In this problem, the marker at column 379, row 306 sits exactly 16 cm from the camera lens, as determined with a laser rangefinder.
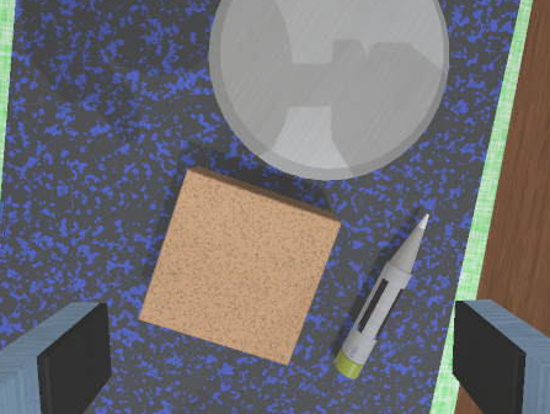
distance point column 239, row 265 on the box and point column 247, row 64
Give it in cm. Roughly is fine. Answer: 9 cm.
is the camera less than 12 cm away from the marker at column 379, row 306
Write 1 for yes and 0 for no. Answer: 0
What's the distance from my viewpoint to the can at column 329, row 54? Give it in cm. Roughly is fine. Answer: 7 cm.
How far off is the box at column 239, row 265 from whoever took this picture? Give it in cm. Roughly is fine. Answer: 14 cm.
